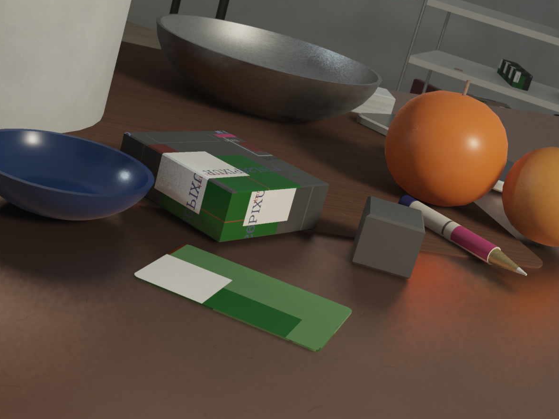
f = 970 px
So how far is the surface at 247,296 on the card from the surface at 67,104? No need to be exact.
8 inches
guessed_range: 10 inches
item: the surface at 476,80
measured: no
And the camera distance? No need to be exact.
94 inches
